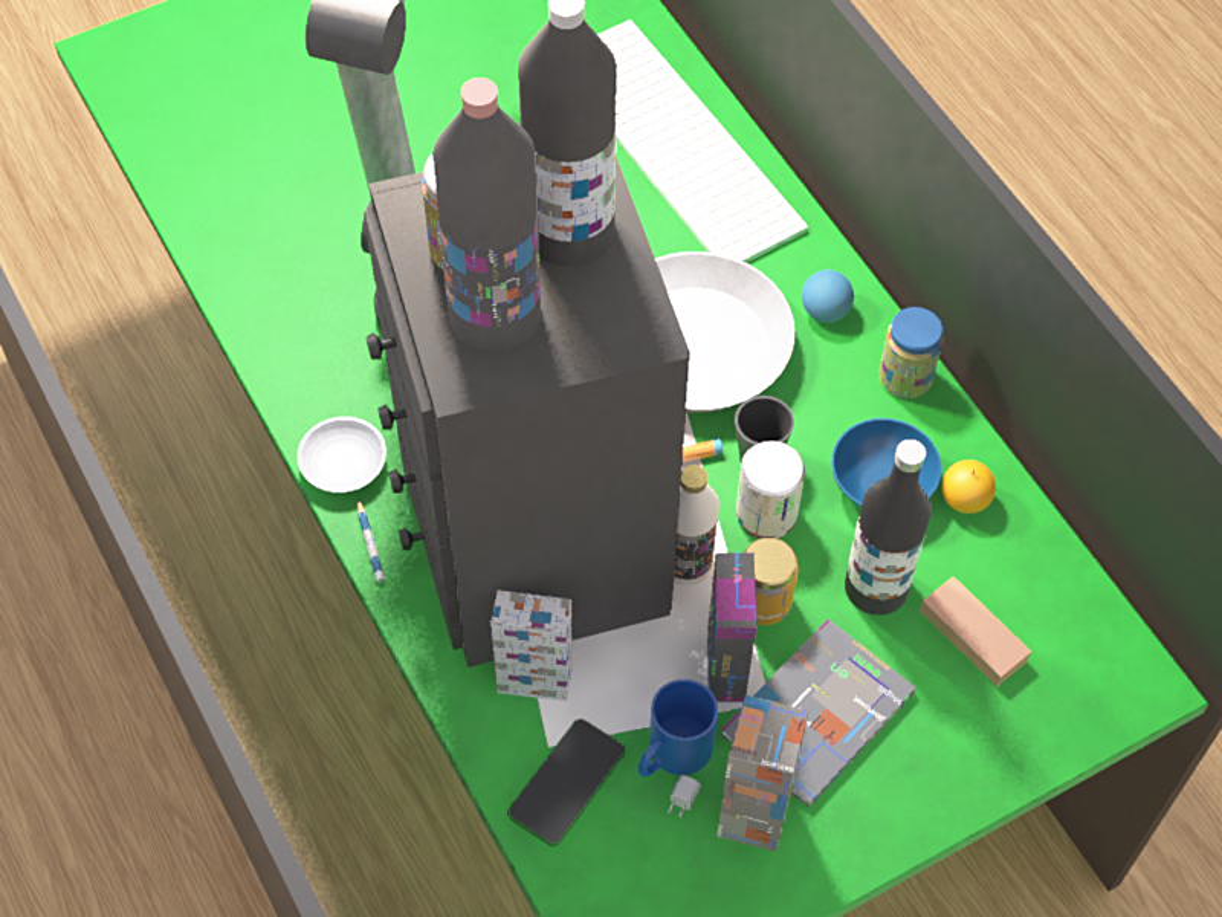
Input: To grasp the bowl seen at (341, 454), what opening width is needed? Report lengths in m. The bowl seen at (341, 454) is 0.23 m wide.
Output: 0.23m.
